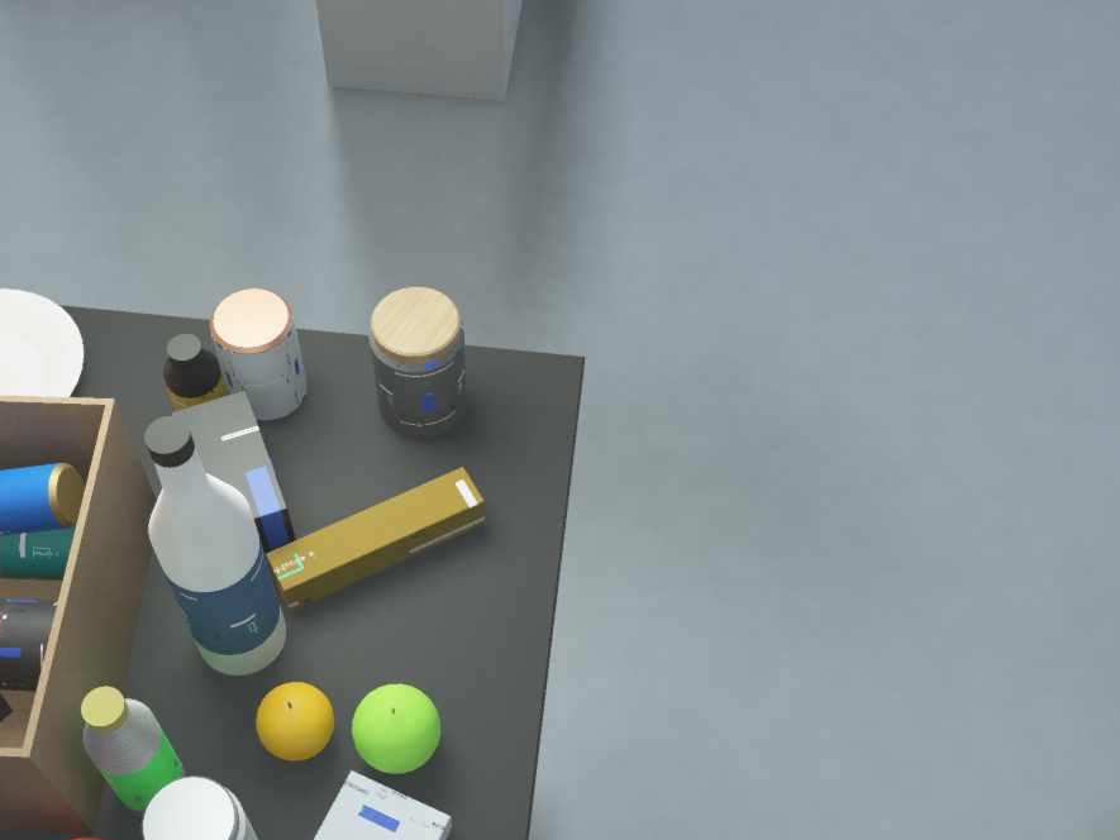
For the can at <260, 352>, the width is 7cm.
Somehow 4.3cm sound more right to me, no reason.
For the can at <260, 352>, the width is 7cm.
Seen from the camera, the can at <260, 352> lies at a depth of 116cm.
